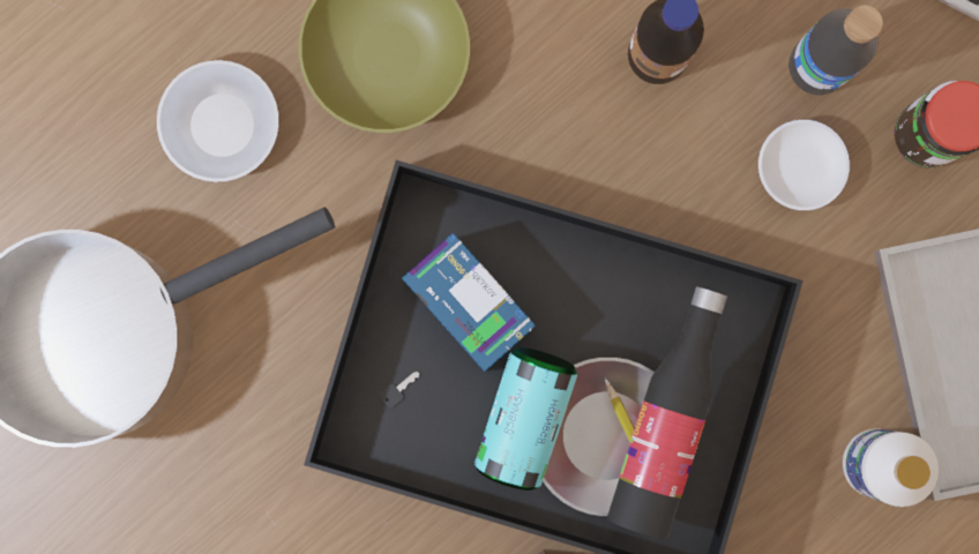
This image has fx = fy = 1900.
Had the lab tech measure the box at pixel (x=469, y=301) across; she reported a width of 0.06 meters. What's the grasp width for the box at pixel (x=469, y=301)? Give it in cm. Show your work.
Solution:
Physical size ~ 6.0 cm (as stated)
There's nothing to calculate: the width is 6.0 cm.
